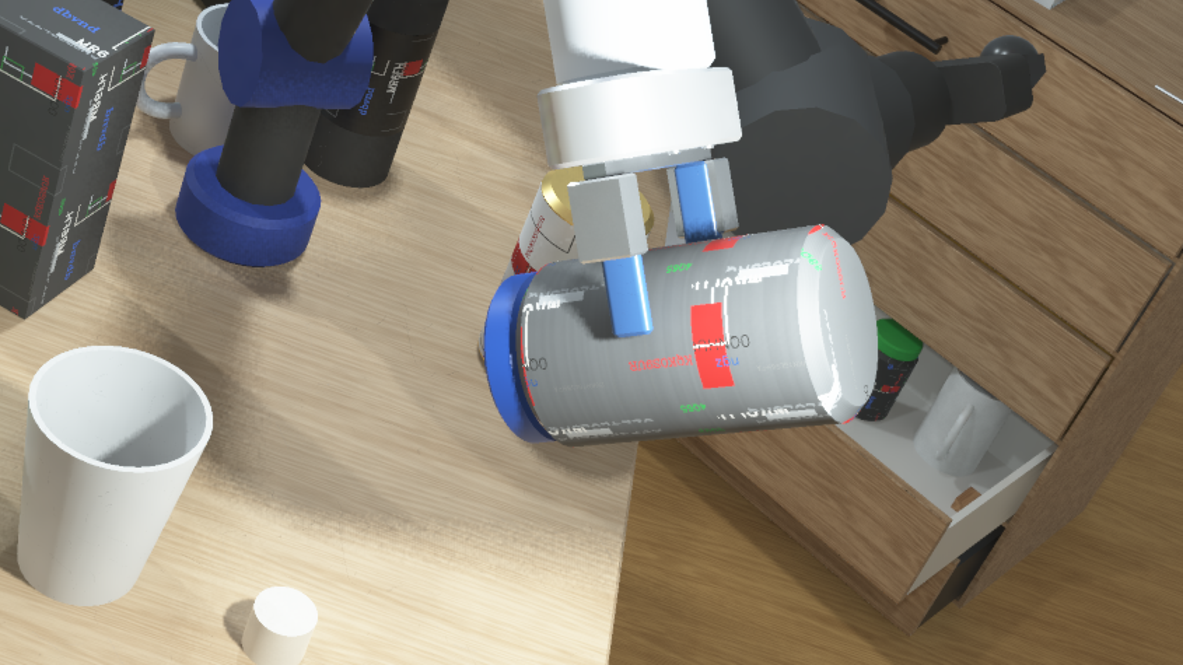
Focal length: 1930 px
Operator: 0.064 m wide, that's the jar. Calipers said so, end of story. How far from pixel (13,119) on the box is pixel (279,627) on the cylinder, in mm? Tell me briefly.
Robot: Straight line: 248mm.
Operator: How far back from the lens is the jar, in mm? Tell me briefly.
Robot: 625mm from the camera.
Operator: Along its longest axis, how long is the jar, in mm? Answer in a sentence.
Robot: It's 133mm long.
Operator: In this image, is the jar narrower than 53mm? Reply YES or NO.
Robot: NO
